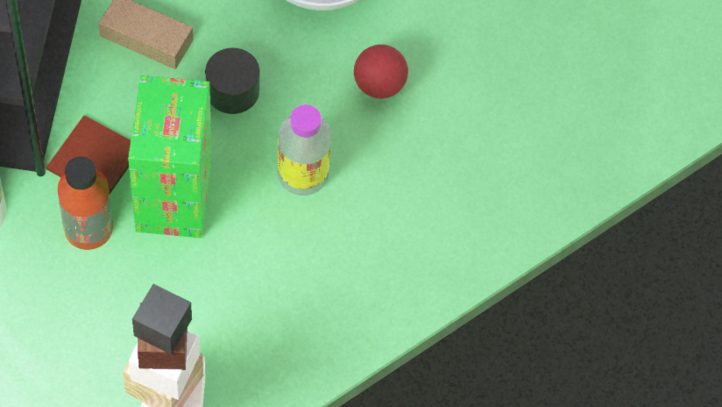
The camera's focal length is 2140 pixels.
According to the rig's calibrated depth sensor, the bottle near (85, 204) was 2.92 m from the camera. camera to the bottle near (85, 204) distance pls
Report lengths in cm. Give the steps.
Distance from the camera: about 292.0 cm (from the question)
There's nothing to calculate: the depth is 292.0 cm.
